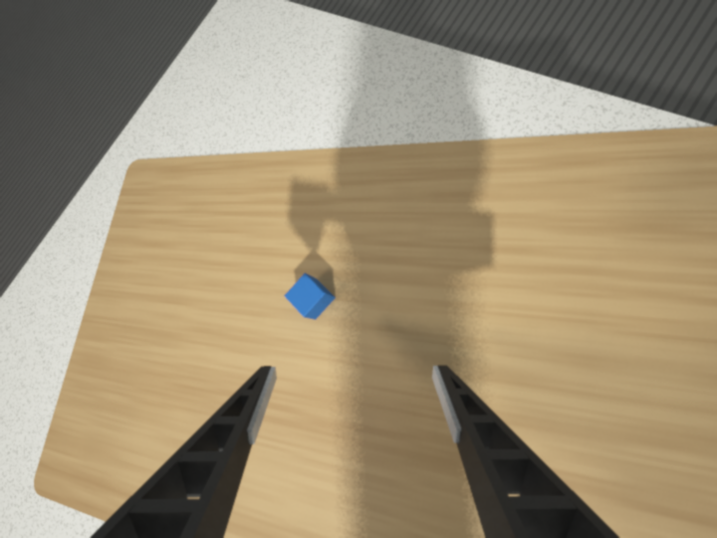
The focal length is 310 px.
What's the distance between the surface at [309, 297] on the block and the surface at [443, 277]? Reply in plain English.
They're about 3.2 in apart.
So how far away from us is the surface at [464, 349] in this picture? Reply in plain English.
That's 6.9 in.
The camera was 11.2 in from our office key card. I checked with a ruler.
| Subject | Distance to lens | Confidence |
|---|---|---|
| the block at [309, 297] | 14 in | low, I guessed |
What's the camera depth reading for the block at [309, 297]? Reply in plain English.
The block at [309, 297] sits about 7.4 in away.
